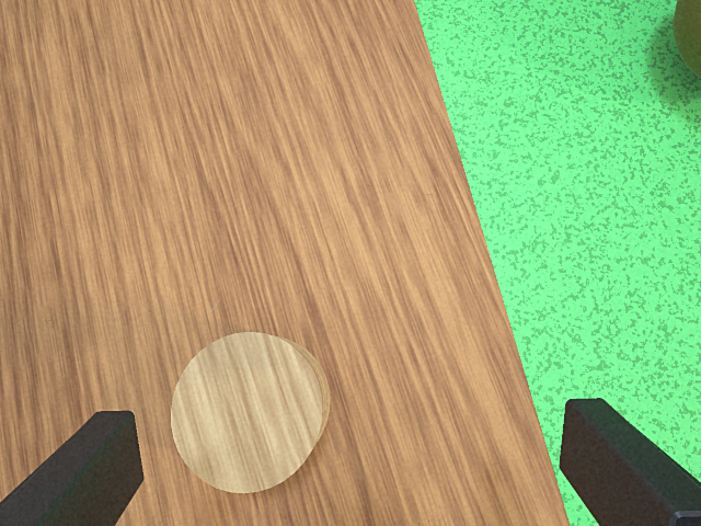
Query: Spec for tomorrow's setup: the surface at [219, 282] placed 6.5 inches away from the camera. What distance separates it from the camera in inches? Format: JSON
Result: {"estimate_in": 7.6}
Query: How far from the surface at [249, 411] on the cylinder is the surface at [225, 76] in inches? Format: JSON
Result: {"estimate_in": 6.4}
